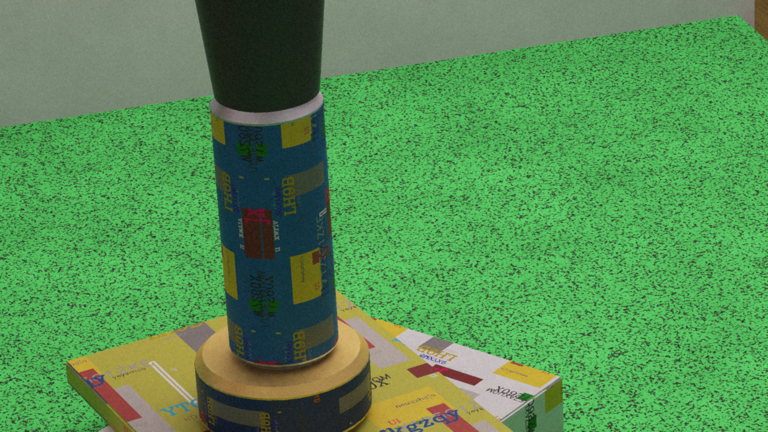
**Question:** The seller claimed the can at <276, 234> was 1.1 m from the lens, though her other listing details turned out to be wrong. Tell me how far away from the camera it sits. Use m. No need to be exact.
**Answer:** approximately 1.3 m

